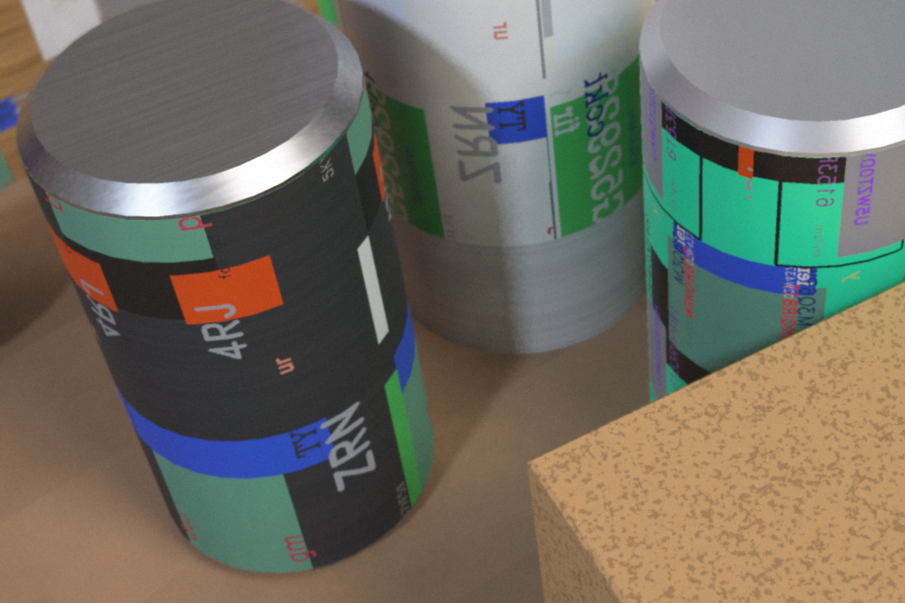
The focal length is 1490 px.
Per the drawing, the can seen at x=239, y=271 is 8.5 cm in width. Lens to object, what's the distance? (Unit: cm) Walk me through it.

Real span ≈ 8.5 cm, as given
Edges: (98, 343), (391, 220)
Apparent span = sqrt((391 - 98)^2 + (343 - 220)^2) = 318 px
Distance = focal length * real span / apparent span = 1490 * 8.5 / 318 = 39.8 cm
